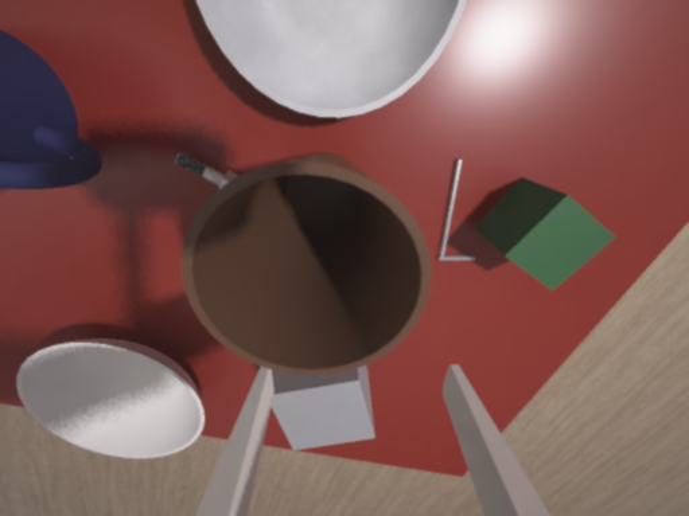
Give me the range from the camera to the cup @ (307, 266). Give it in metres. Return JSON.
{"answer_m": 0.154}

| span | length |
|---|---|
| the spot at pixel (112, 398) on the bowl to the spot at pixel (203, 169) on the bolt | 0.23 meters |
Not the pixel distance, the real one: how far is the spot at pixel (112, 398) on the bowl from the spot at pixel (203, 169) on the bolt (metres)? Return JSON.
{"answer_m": 0.23}

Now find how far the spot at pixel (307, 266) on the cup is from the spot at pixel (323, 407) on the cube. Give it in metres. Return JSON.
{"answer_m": 0.095}

